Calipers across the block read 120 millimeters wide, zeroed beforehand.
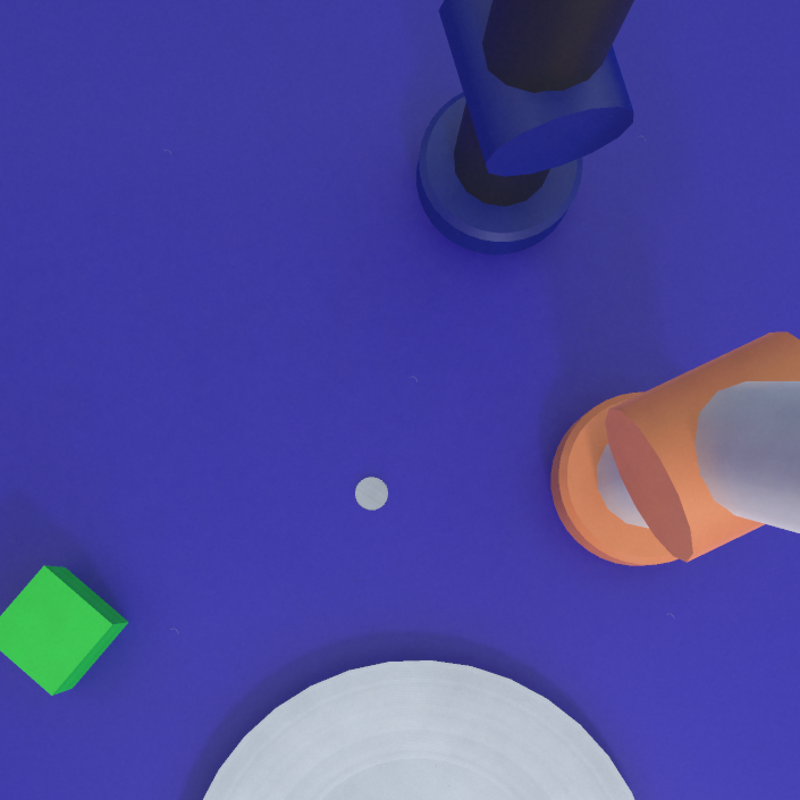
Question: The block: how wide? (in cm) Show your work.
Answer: True size: about 12.0 cm (your figure)
No estimate is needed, so the answer is 12.0 cm.
